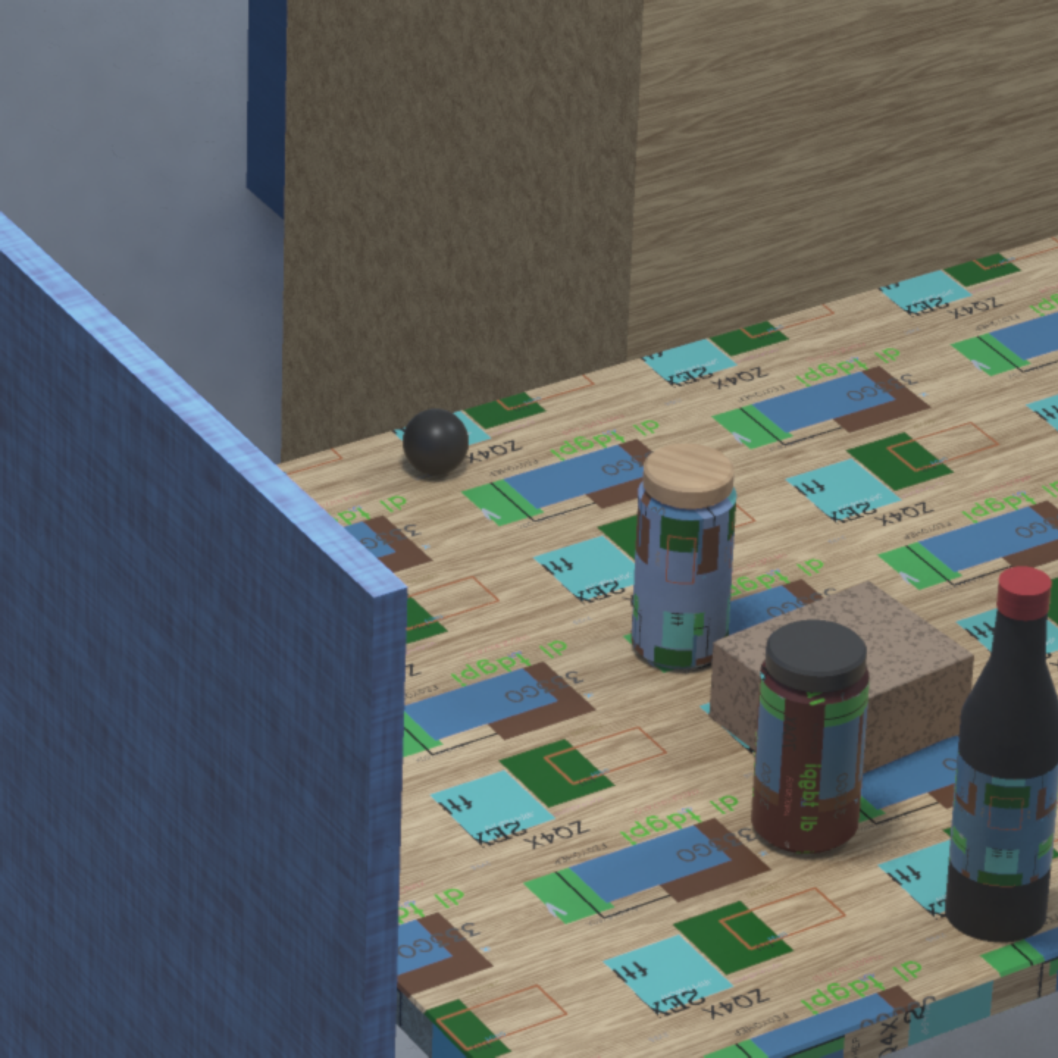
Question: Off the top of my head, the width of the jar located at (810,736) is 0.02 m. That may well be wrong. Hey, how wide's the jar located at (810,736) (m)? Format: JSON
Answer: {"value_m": 0.06}

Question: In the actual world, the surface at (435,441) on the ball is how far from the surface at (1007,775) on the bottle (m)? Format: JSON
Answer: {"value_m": 0.59}

